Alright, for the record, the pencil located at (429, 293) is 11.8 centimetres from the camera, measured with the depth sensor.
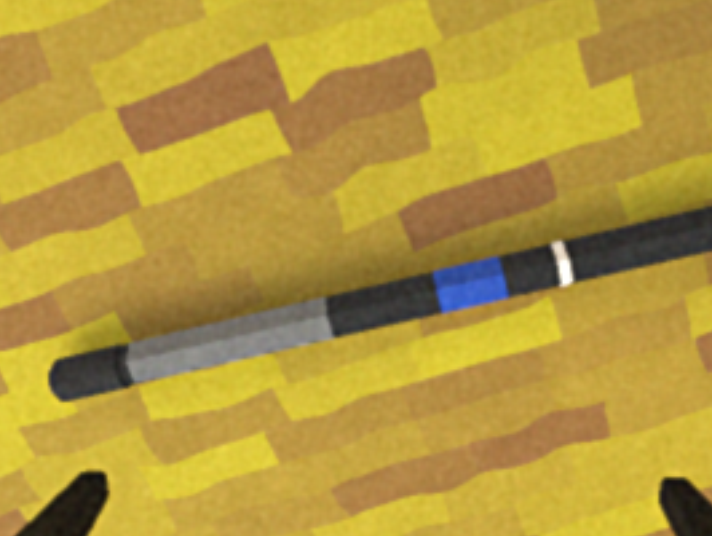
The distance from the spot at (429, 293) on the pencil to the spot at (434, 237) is 1.1 centimetres.
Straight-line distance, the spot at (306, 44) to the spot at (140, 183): 3.7 centimetres.
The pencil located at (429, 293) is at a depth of 11.8 centimetres.
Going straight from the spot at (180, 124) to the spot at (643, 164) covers 7.8 centimetres.
